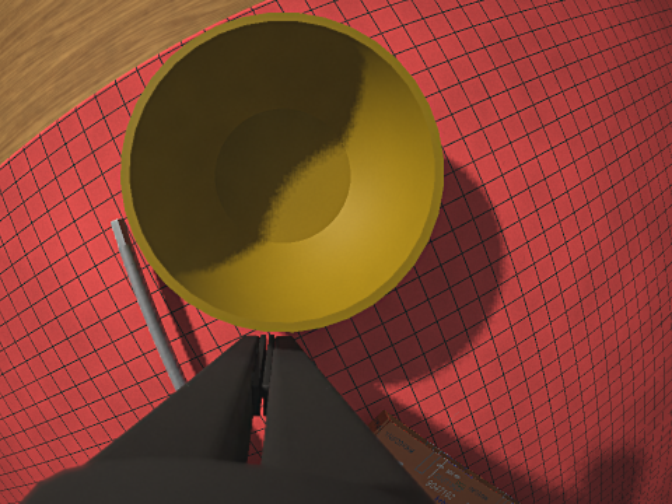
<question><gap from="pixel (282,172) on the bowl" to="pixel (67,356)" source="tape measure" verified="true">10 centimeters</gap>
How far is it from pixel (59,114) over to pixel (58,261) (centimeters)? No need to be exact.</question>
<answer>80</answer>
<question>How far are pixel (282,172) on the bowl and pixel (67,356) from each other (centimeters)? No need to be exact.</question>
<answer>10</answer>
